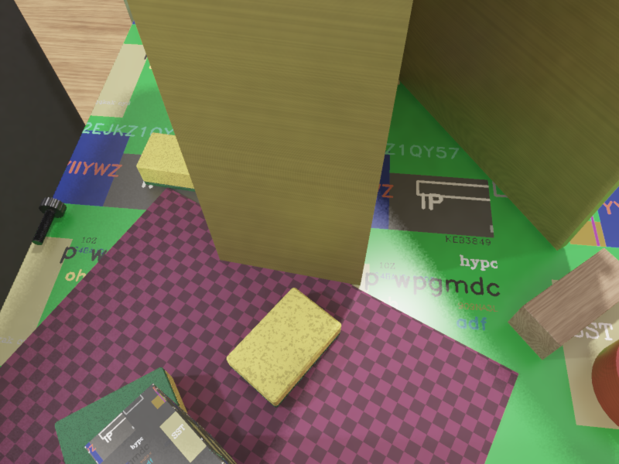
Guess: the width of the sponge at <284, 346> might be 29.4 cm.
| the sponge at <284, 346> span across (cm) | 7 |
